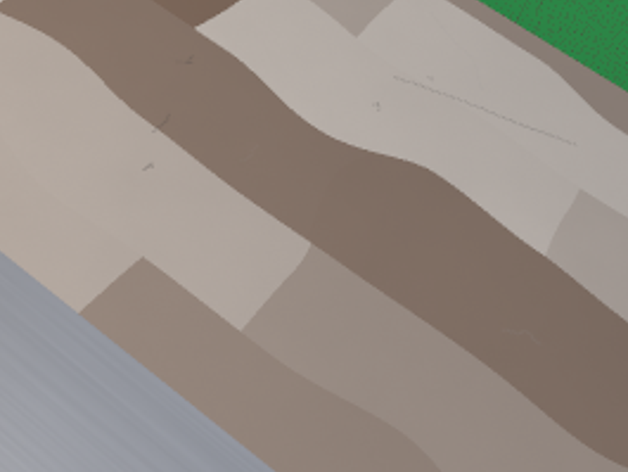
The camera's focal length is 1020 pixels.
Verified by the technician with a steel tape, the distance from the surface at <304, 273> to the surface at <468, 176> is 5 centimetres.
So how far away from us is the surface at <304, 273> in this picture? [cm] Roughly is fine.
21 centimetres

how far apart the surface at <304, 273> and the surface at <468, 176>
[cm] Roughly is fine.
5 centimetres

